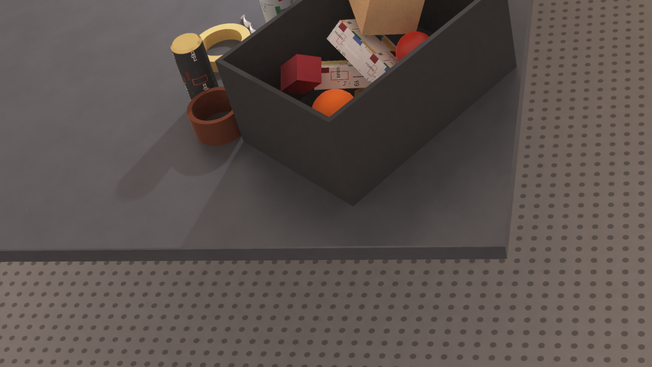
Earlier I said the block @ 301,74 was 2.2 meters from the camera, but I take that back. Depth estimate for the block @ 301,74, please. 1.9 meters
